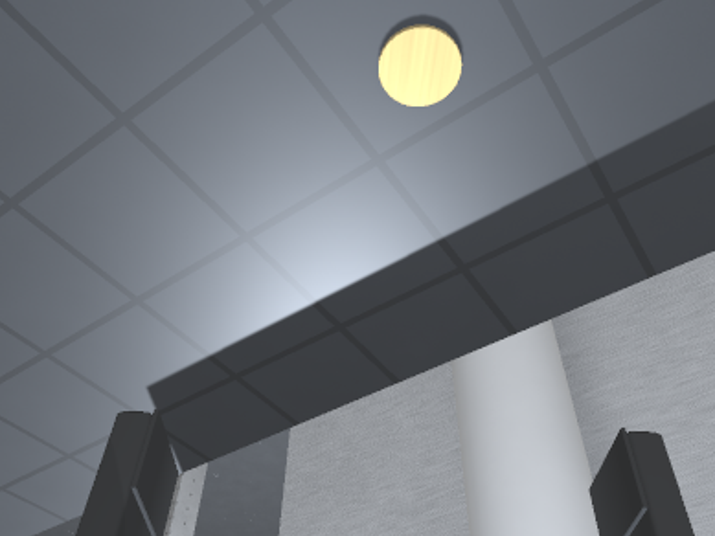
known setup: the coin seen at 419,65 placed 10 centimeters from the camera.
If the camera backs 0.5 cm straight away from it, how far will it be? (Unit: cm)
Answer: 10.5 cm
